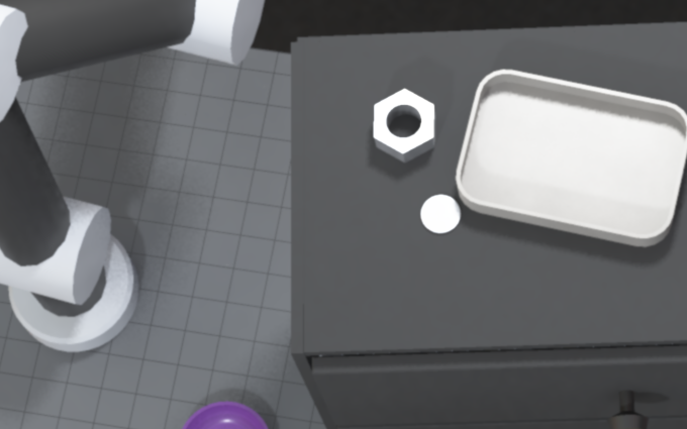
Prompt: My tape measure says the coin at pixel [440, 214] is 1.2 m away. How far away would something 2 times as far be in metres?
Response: 2.4 m

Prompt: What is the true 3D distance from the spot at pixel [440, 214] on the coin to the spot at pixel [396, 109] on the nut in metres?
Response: 0.06 m

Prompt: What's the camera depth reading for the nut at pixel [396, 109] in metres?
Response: 1.21 m

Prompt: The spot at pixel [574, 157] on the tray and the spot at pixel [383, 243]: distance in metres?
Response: 0.11 m

